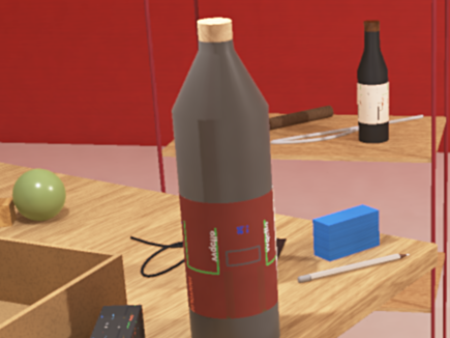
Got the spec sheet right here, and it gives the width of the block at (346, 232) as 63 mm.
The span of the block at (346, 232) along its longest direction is 103 mm.
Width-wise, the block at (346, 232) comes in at 63 mm.
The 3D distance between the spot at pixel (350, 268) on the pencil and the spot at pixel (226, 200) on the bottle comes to 342 mm.
